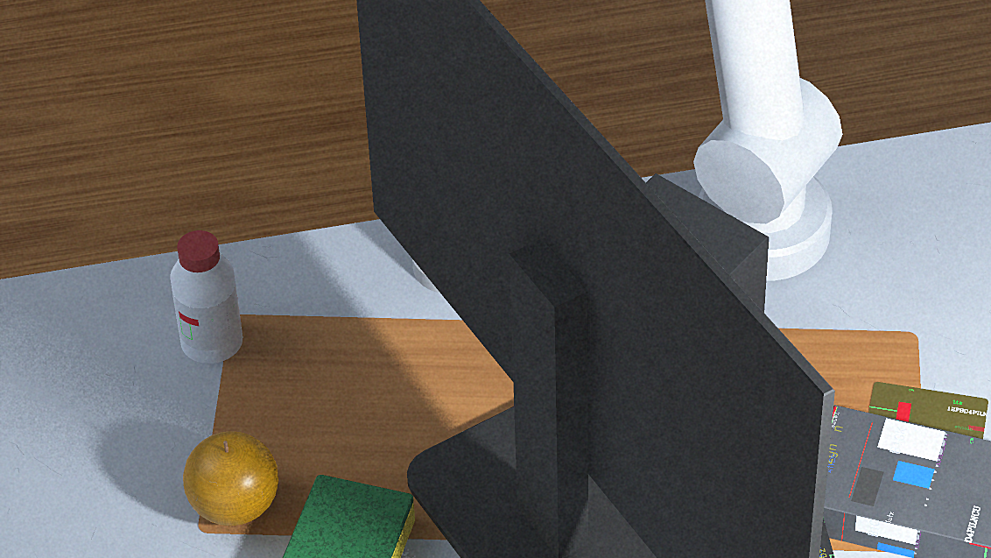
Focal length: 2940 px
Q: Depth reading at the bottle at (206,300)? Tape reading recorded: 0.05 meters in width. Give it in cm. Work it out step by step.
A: Actual size = 5.0 cm (given)
Edges: (174, 301), (236, 292)
Size in pixels = √((236 - 174)² + (301 - 292)²) = 63 px
Distance = focal length · actual size / size in pixels = 2940 · 5.0 / 63 = 233.3 cm
